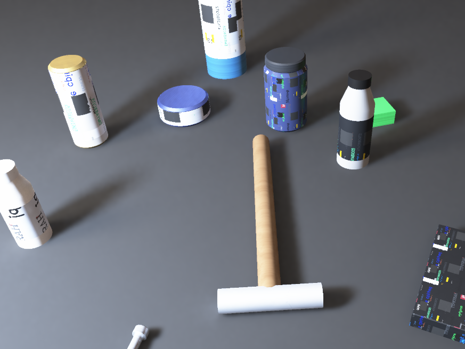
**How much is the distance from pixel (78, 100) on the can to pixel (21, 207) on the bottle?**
about 21.1 cm

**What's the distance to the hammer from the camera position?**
about 56.2 cm

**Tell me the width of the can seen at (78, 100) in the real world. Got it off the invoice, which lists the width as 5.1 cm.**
5.1 cm

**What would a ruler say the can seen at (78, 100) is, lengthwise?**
about 14.1 cm

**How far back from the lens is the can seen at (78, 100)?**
about 72.6 cm

